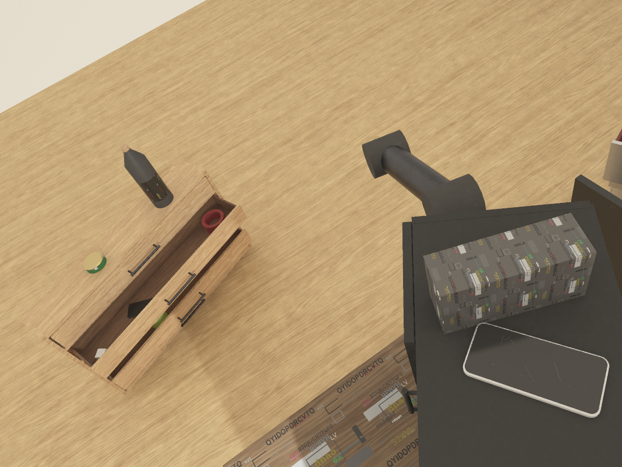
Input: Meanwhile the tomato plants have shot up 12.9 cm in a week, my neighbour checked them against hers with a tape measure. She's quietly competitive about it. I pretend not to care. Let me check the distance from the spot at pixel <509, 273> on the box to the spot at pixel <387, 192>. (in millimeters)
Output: 2076 millimeters
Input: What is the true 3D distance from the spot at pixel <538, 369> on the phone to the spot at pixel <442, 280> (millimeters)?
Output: 151 millimeters
